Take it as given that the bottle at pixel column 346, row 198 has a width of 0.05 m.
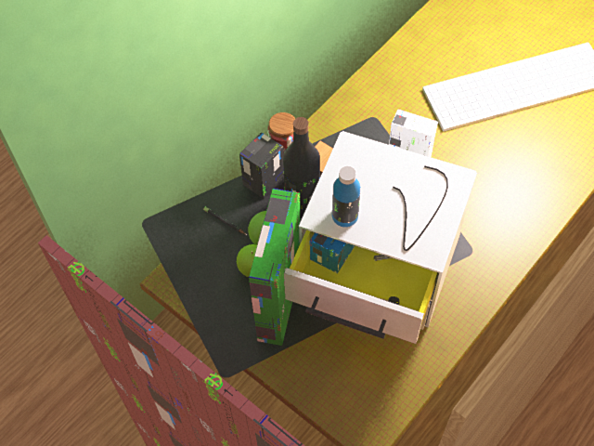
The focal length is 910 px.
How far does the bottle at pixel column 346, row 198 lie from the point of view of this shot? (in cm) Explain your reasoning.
Actual size = 5.0 cm, as given
Edges: (332, 196), (359, 196)
Size in the image = 359 - 332 = 27 px
Depth = focal length * actual size / size in the image = 910 * 5.0 / 27 = 168.5 cm
